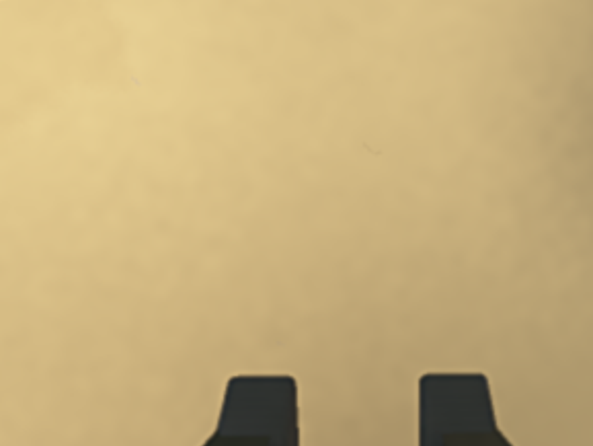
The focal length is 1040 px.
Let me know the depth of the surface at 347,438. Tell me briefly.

The surface at 347,438 is at a depth of 26.6 cm.

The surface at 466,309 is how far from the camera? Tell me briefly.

Measured from the camera, the surface at 466,309 is 24.3 cm away.

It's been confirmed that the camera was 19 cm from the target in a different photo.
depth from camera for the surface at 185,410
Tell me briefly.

The camera is separated from the surface at 185,410 by 28.3 cm.

